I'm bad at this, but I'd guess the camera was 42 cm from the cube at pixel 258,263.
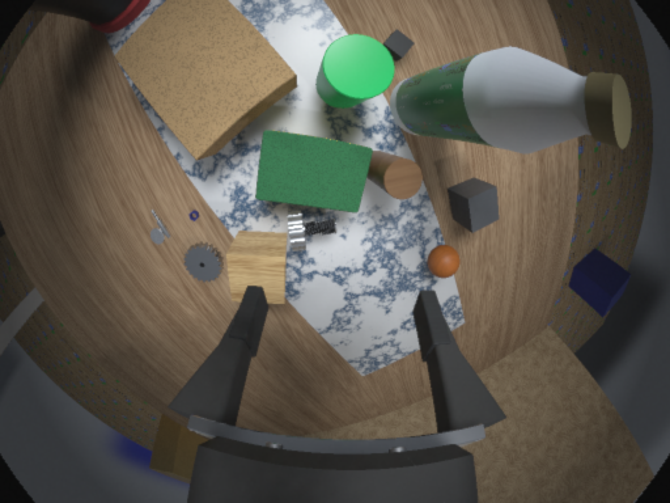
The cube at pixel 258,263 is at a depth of 20 cm.
